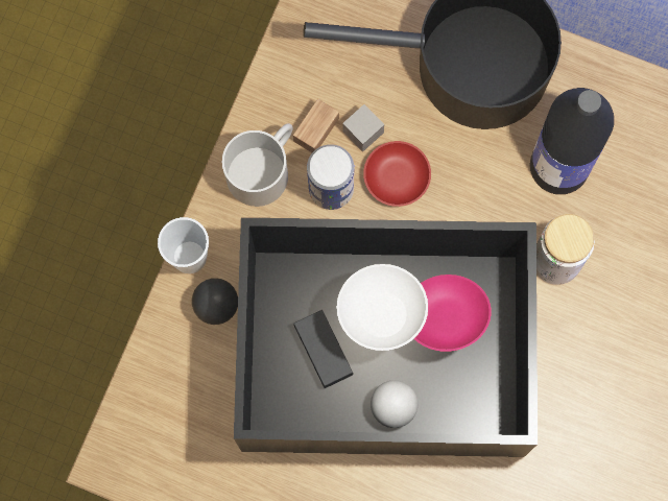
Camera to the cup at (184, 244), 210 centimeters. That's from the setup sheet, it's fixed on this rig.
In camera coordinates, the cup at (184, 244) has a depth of 210 centimeters.
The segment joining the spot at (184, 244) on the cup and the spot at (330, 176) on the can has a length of 22 centimeters.
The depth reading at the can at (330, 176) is 201 centimeters.
